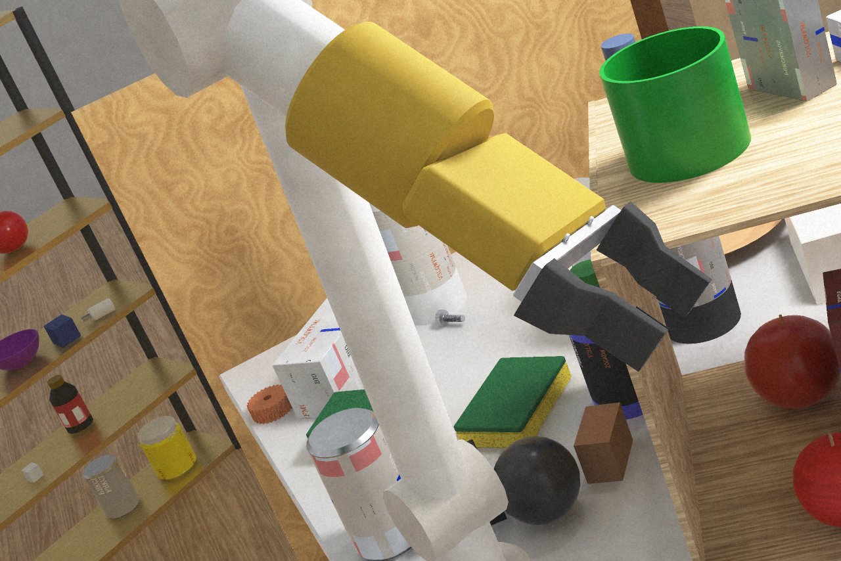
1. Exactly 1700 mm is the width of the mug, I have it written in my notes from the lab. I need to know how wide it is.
I think there's been a mix-up: it looks like 86 mm, not 1700 mm.
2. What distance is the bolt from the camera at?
1461 mm
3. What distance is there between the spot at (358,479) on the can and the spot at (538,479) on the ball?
151 mm
